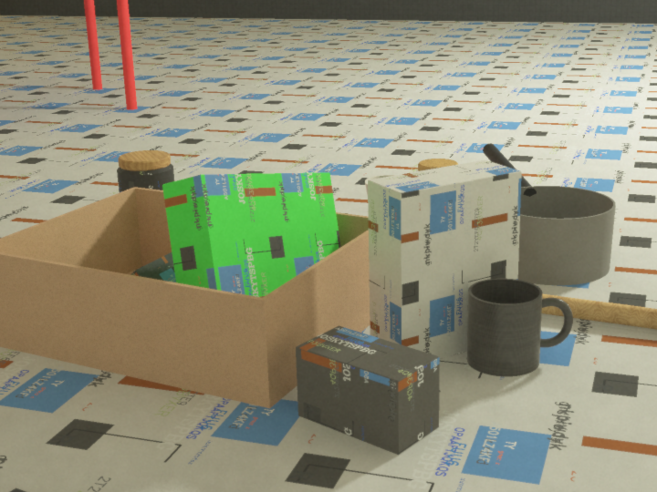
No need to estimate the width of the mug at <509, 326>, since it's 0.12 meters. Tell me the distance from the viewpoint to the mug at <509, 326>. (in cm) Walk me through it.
Actual span ≈ 12.0 cm (as stated)
Edge pixels: (467, 327), (571, 327)
Apparent span = 571 − 467 = 104 px
Focal length ≈ 990 px
Depth = focal length × actual span ÷ apparent span = 990 × 12.0 ÷ 104 = 114.2 cm
